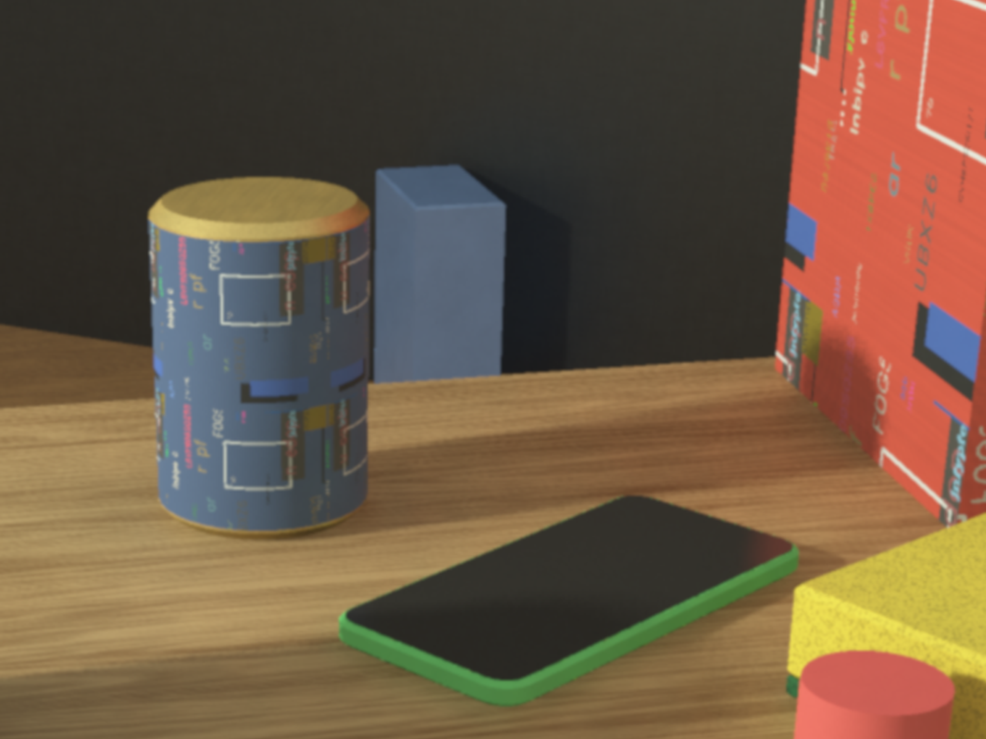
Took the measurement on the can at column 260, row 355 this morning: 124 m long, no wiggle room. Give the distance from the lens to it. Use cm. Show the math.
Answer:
124 m can't be right, so I'll go by the picture.
Physical size: about 12.4 cm
Endpoints: (259, 178), (259, 539)
Apparent size = 539 - 178 = 361 px
Focal length: about 2160 px
Distance = focal length * physical size / apparent size = 2160 * 12.4 / 361 = 74.2 cm
